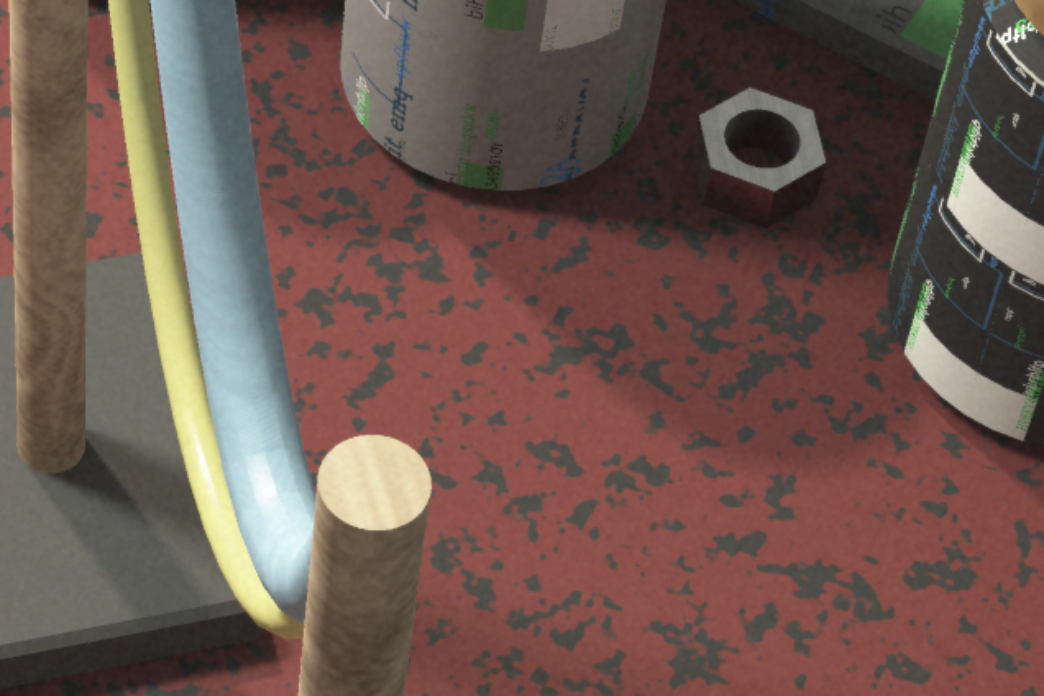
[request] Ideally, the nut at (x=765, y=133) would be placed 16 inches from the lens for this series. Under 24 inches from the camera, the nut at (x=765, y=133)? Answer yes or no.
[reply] No.
